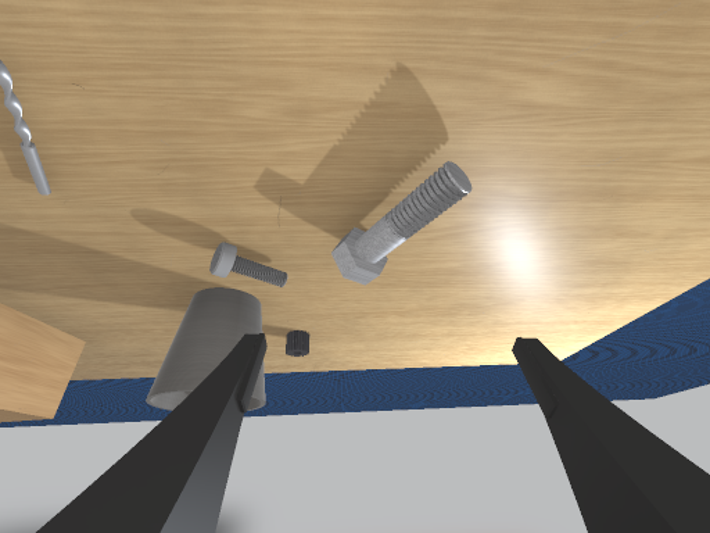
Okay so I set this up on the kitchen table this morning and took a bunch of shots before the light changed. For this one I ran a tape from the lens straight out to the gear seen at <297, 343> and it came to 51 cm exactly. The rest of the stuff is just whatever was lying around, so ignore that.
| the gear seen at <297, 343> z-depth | 51 cm. |
